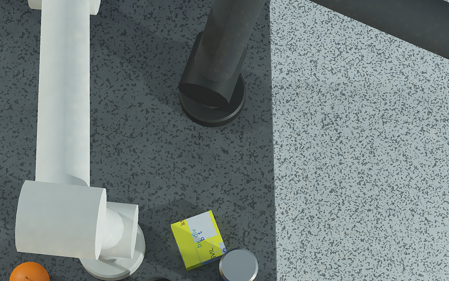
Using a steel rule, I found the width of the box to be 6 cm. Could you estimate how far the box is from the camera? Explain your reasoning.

True size ≈ 6.0 cm (as stated)
Edge pixels: (178, 247), (219, 232)
Apparent size = sqrt((219 - 178)^2 + (247 - 232)^2) = 44 px
Focal length ≈ 1240 px
Distance from the camera = focal length * true size / apparent size = 1240 * 6.0 / 44 = 169.1 cm
